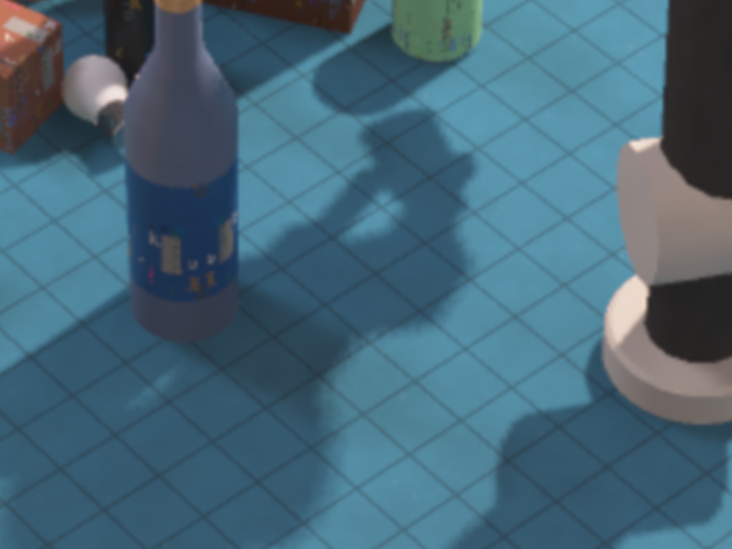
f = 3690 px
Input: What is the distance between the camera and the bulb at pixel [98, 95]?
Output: The depth is 2.65m.
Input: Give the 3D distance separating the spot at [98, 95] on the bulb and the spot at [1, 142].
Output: Looks like 0.08m.
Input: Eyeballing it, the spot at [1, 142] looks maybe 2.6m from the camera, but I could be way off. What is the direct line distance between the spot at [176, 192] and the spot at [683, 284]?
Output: I'd say 0.34m.
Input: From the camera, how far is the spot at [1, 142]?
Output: Close to 2.66m.
